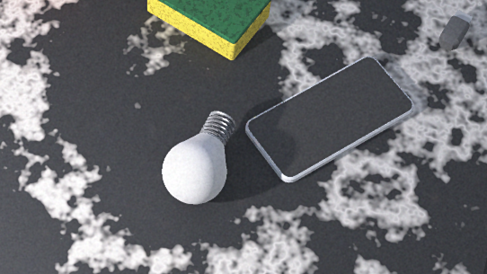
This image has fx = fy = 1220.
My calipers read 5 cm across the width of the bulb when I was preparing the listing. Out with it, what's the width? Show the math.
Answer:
Real size ≈ 5.0 cm (your figure)
No estimate is needed, so the answer is 5.0 cm.
